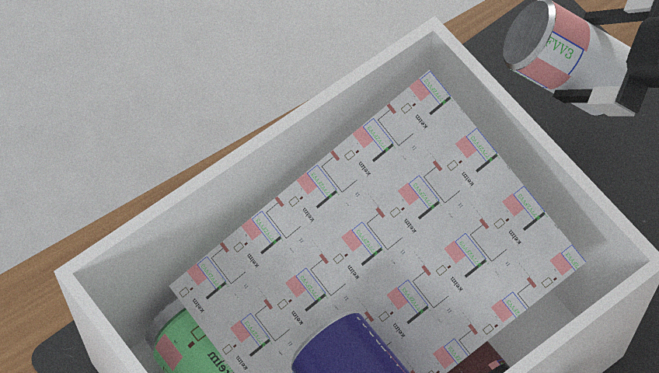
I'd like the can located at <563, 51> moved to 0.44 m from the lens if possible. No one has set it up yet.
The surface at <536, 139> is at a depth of 1.3 m.
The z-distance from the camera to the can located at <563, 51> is 1.41 m.
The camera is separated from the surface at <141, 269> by 1.32 m.
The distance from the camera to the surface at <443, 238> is 1.3 m.
